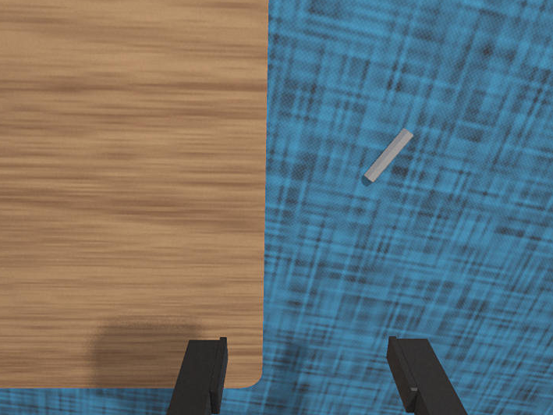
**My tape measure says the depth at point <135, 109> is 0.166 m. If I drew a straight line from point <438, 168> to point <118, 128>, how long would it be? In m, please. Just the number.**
0.149

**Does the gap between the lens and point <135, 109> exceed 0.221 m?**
no

